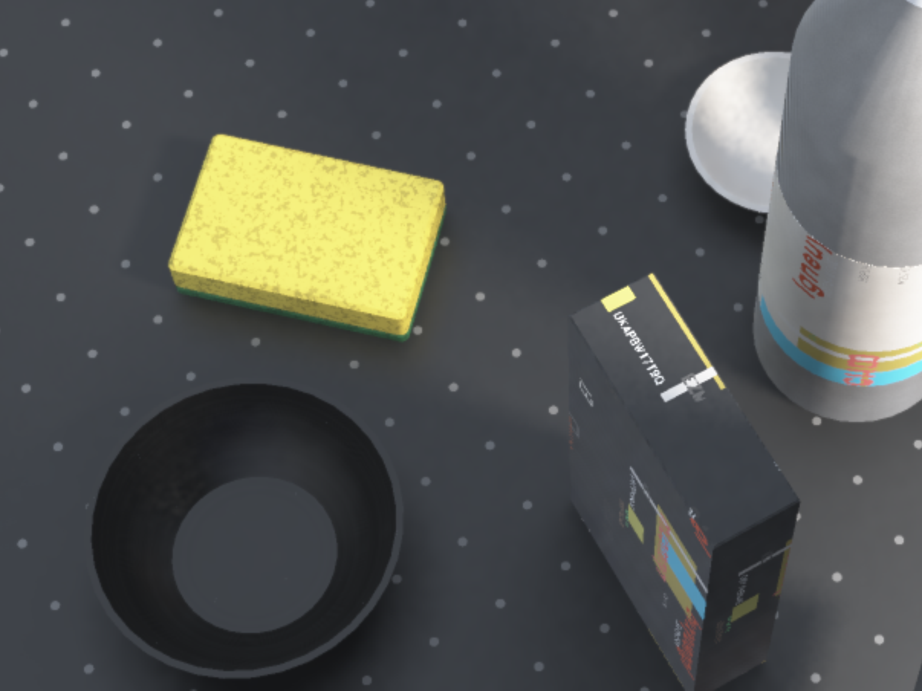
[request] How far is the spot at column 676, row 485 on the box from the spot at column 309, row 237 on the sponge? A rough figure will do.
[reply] Approximately 29 centimetres
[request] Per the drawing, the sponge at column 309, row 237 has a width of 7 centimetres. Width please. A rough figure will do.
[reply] 7 centimetres
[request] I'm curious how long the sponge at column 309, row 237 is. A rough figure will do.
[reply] Approximately 10 centimetres
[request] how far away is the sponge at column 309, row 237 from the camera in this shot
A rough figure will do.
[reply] Approximately 105 centimetres
